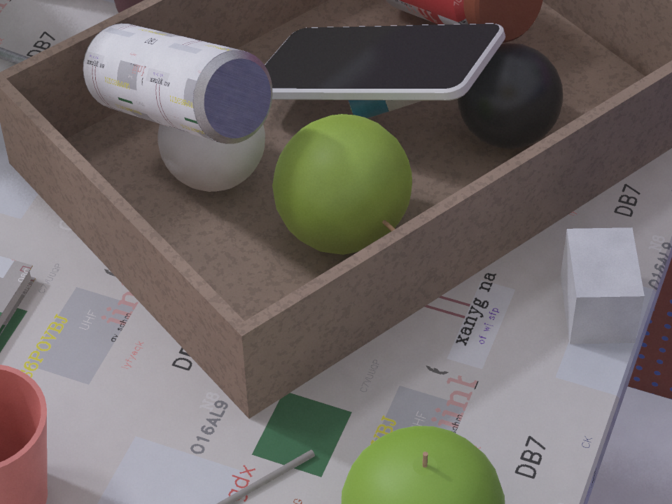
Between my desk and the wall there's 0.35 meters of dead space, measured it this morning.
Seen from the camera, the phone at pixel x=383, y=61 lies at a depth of 1.04 meters.
